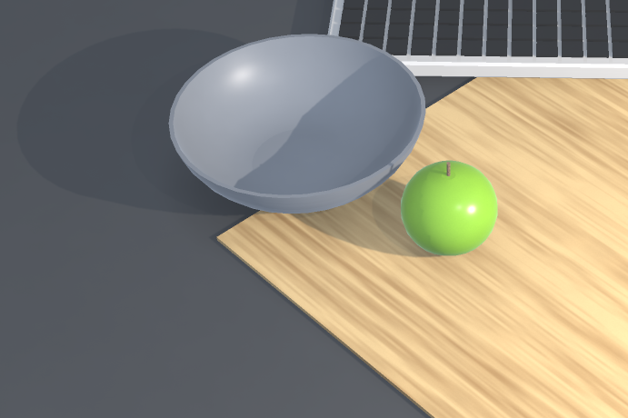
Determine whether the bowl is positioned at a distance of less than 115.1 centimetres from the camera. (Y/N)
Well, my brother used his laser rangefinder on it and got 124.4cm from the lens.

N

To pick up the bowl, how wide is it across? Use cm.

20.2 centimetres

